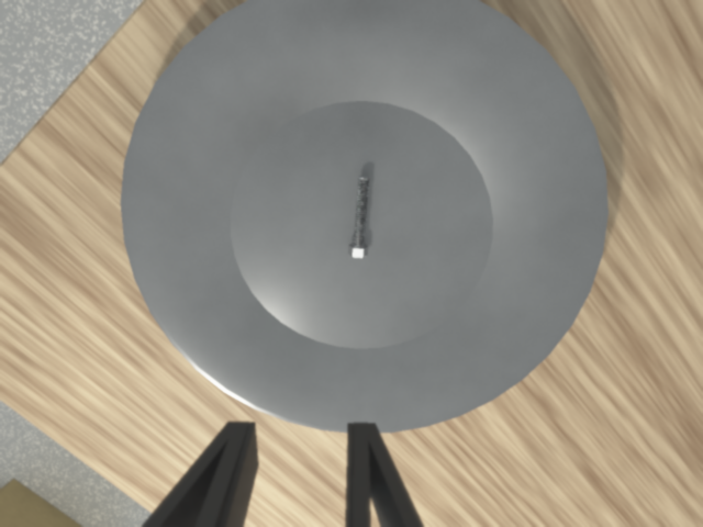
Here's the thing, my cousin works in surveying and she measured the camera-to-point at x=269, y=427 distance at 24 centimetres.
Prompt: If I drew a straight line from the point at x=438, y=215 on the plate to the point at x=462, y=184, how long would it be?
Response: I get 1.5 centimetres.

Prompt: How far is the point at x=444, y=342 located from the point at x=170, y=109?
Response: I get 14 centimetres.

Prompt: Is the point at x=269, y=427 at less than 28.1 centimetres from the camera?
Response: Yep

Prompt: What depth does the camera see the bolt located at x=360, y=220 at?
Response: The camera is 18.7 centimetres from the bolt located at x=360, y=220.

